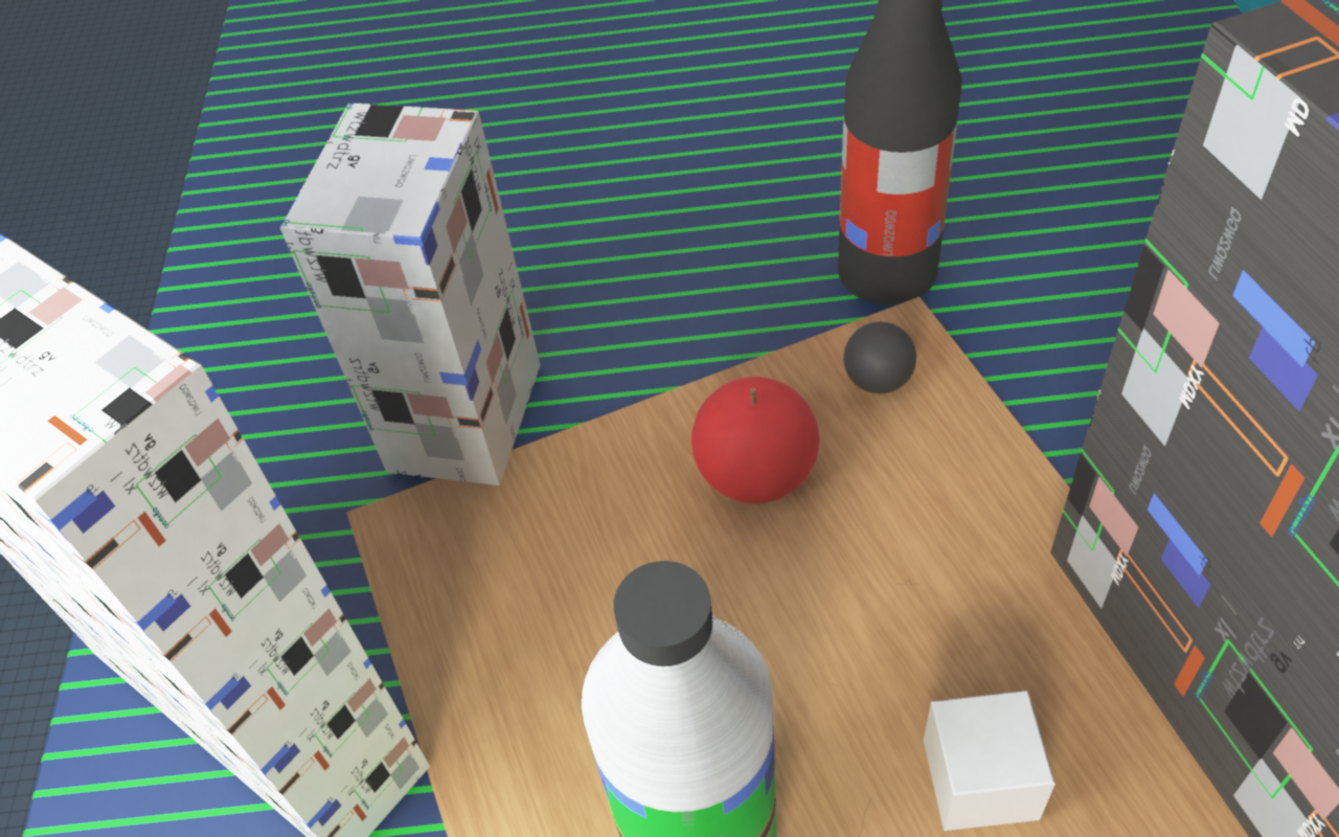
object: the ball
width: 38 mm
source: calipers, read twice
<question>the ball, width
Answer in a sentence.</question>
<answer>In reality, the ball is 38 mm wide.</answer>
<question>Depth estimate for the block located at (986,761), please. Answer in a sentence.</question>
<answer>The scene depth at the block located at (986,761) is 513 mm.</answer>
